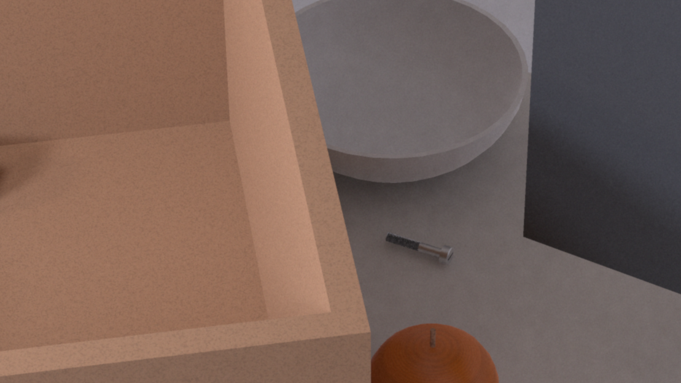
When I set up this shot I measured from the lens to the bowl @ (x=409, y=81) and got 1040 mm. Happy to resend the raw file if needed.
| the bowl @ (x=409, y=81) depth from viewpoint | 1040 mm |
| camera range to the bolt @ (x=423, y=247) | 963 mm |
